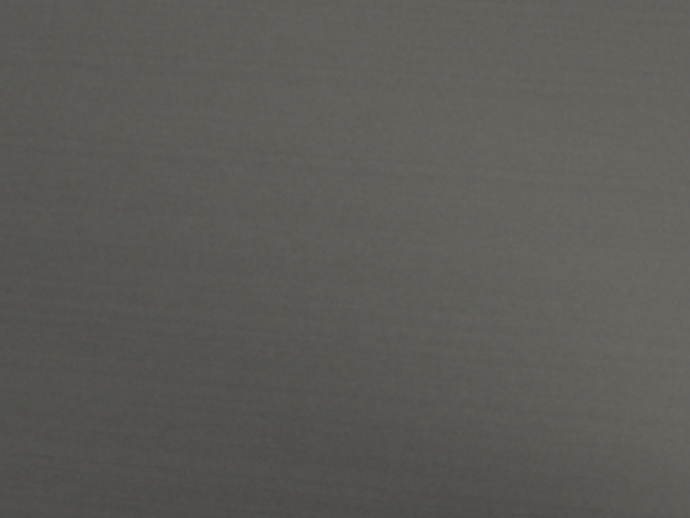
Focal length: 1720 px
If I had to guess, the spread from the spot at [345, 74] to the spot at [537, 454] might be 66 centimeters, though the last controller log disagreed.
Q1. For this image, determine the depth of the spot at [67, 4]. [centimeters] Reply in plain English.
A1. Approximately 35.9 cm.

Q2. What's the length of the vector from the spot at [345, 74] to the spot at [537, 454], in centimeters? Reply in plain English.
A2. It's about 11.4 cm.

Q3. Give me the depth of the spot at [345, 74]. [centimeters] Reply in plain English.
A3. I'd say 36.1 cm.

